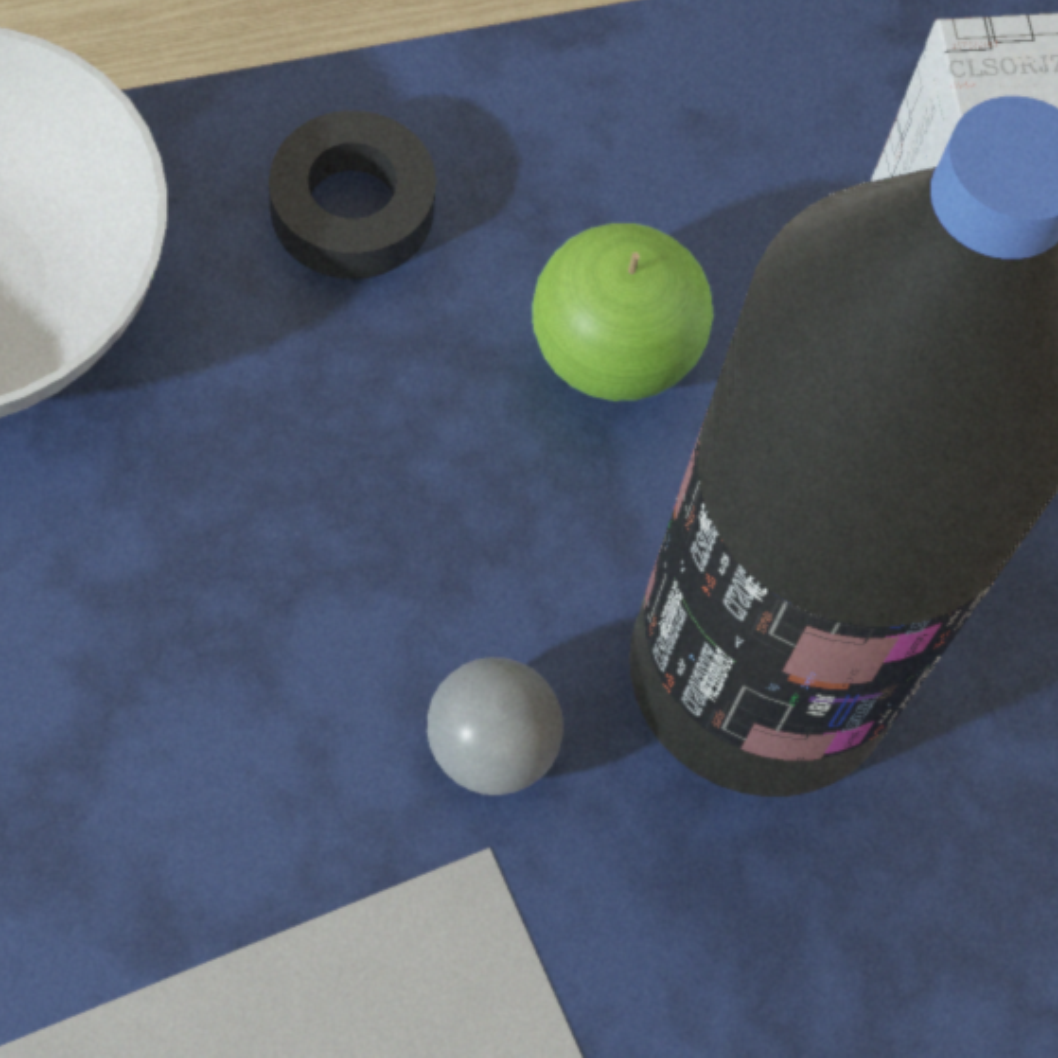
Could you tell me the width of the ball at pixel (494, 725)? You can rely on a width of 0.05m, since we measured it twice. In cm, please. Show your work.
Physical size ≈ 5.0 cm, as given
There's nothing to calculate: the width is 5.0 cm.
